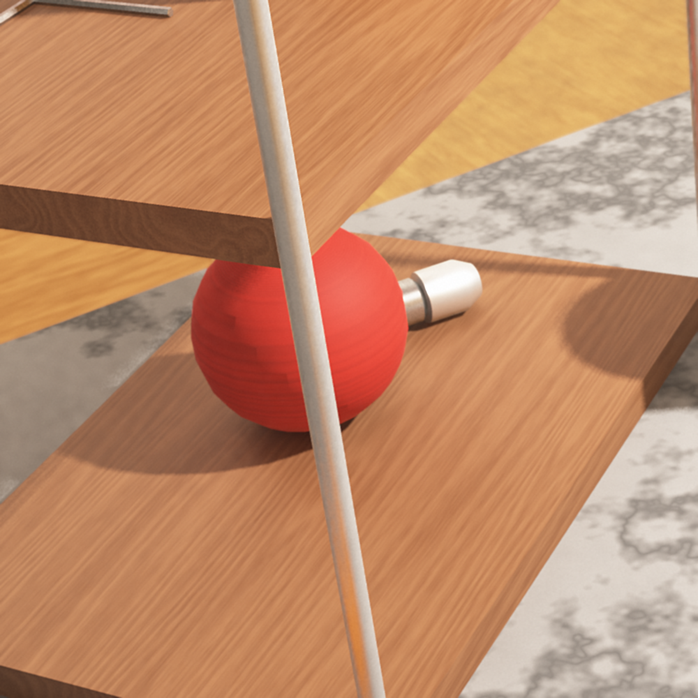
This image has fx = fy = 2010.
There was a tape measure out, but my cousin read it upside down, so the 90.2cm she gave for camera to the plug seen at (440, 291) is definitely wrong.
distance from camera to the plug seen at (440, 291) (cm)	81.3
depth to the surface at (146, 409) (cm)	80
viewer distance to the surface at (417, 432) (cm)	76
